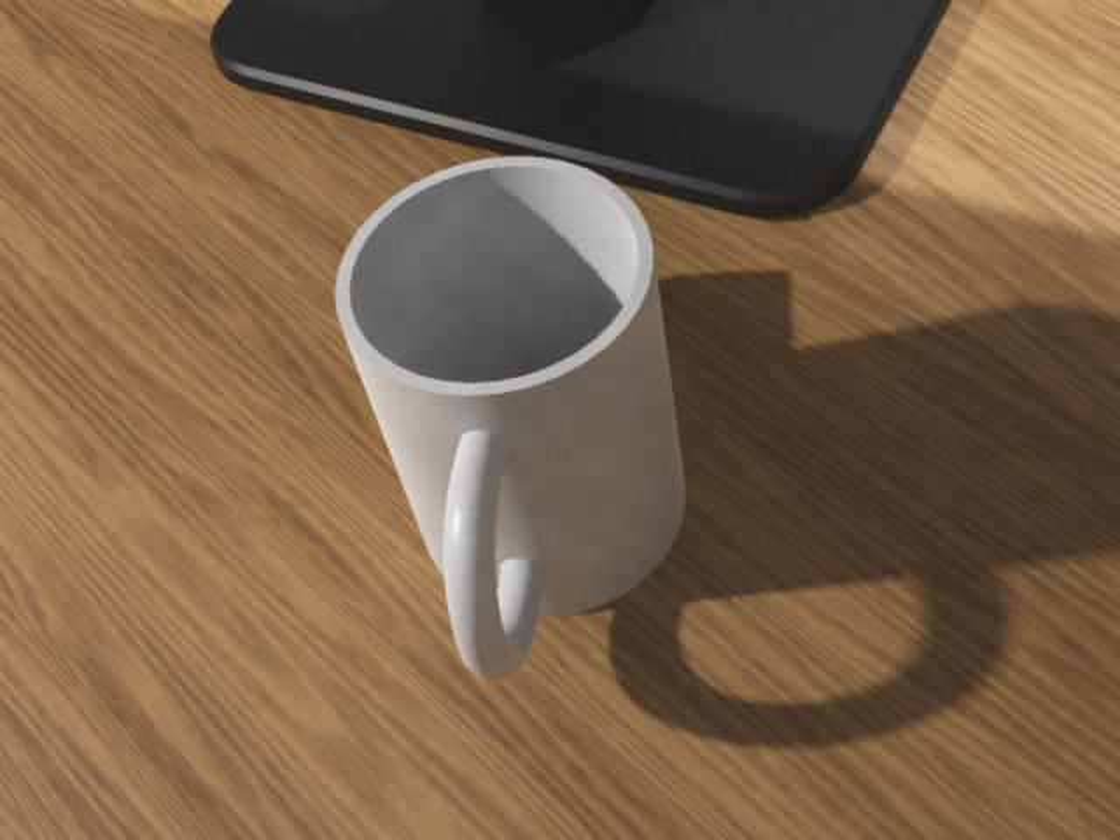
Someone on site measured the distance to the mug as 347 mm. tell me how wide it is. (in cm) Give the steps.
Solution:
Depth ≈ 34.7 cm (as stated)
Endpoints: (393, 454), (666, 355)
Apparent size = sqrt((666 - 393)^2 + (454 - 355)^2) = 290 px
Focal length ≈ 1520 px
Real size = depth * apparent size / focal length = 34.7 * 290 / 1520 = 6.6 cm
